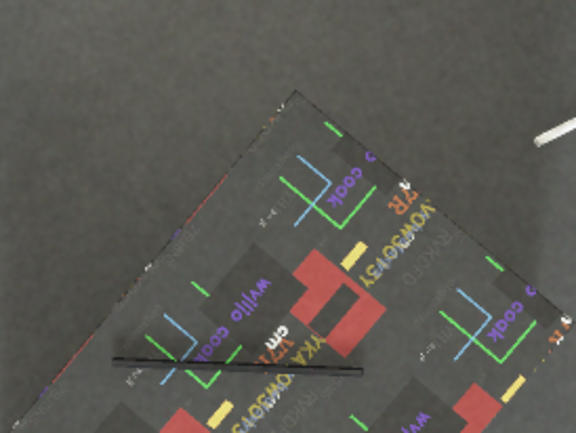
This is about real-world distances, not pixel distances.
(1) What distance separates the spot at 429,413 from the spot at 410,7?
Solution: 15.7 centimetres
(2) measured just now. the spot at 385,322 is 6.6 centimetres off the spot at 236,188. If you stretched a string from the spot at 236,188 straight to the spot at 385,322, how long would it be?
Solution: 6.6 centimetres
